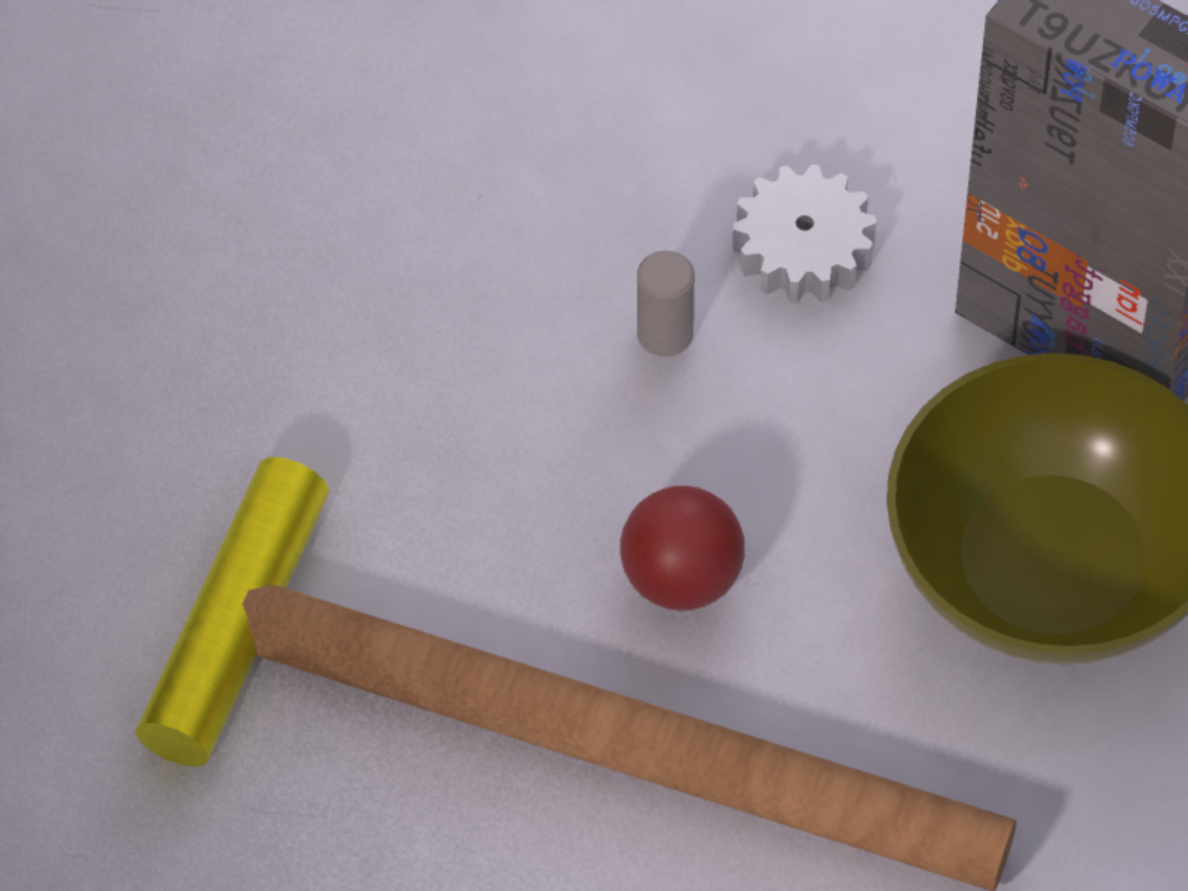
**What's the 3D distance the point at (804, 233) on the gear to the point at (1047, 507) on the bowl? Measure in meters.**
0.14

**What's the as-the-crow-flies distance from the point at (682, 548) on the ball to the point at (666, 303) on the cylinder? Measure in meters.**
0.1

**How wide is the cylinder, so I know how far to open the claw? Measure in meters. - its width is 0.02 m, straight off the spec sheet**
0.02

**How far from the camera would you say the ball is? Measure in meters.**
1.71

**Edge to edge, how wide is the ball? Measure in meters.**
0.04

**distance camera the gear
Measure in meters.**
1.81

